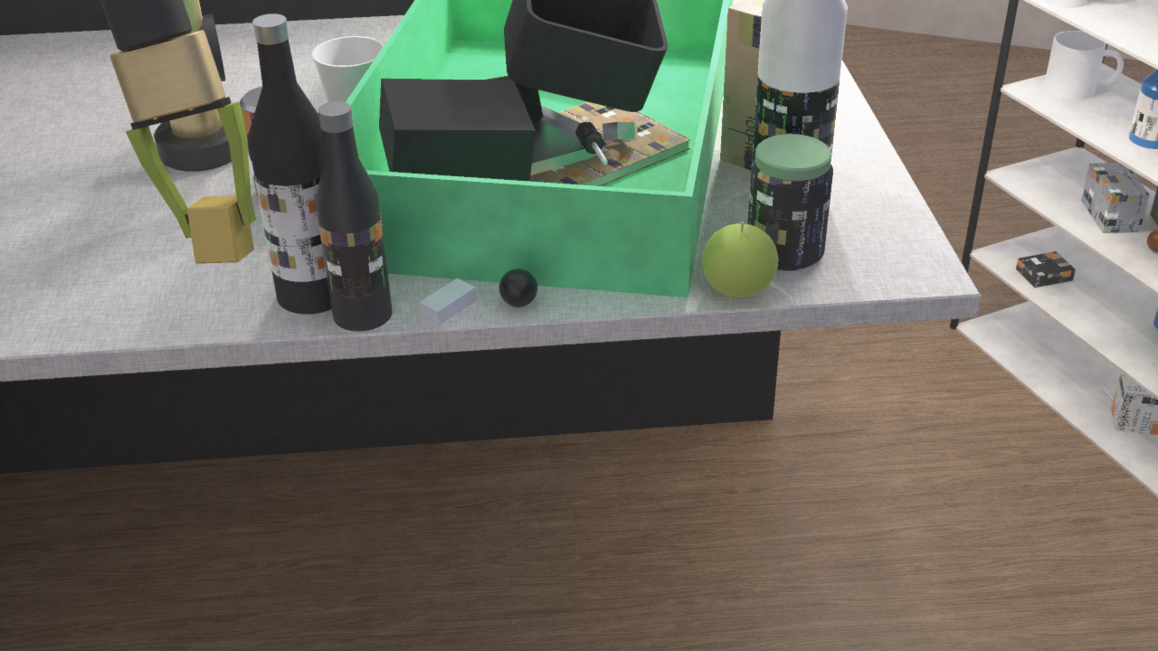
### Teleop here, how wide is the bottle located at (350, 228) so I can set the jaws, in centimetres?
about 5.9 cm

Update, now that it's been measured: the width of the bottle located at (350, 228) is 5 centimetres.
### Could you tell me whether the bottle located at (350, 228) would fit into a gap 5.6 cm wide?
yes

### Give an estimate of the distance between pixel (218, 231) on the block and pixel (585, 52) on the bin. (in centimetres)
about 42.1 cm

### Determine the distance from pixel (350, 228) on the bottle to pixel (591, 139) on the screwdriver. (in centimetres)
about 26.8 cm

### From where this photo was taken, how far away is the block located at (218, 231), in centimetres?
about 98.9 cm

